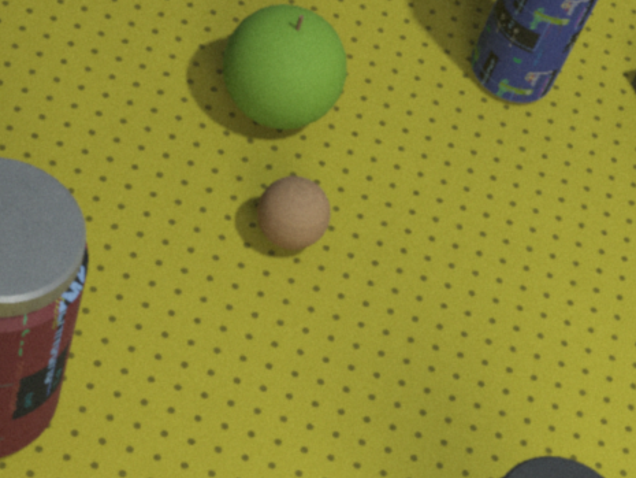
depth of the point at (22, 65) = 1000 mm.
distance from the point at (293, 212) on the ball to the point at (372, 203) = 76 mm.
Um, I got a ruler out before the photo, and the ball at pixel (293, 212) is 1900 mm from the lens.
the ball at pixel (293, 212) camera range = 1900 mm.
